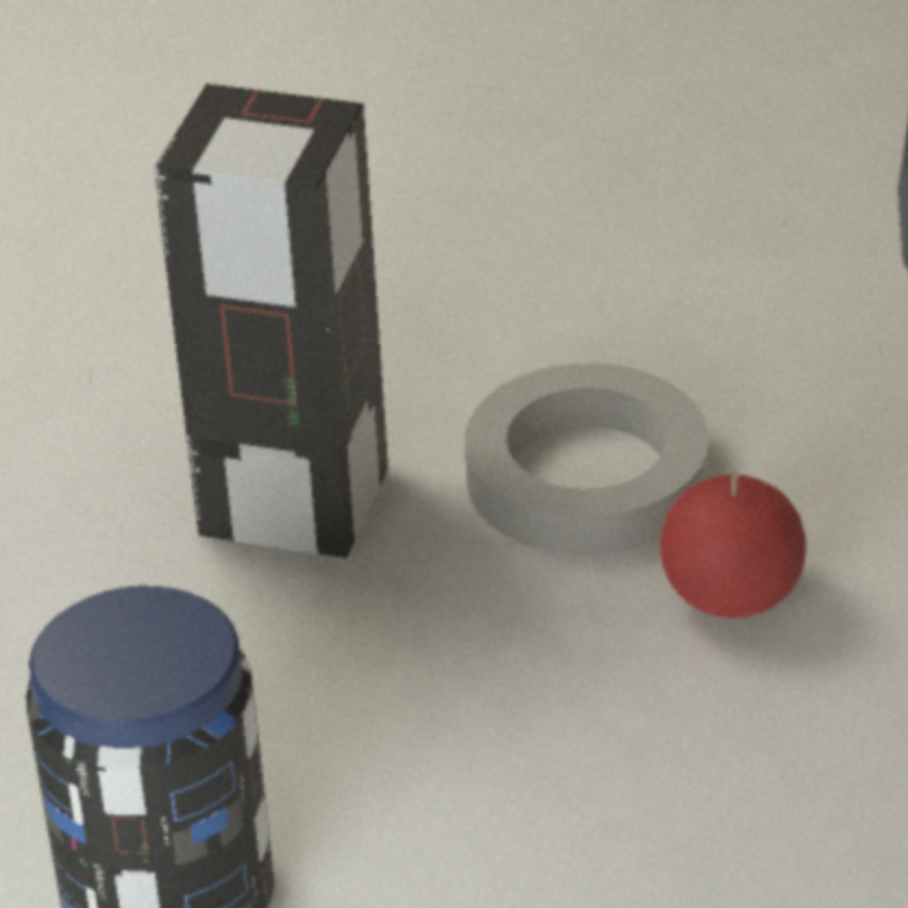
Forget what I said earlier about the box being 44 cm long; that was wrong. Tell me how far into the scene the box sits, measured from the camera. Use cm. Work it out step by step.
Actual span ≈ 21.5 cm
Edge pixels: (256, 91), (287, 547)
Apparent span = √((287 - 256)² + (547 - 91)²) = 457 px
Focal length ≈ 3130 px
Depth = focal length · actual span / apparent span = 3130 · 21.5 / 457 = 147.3 cm
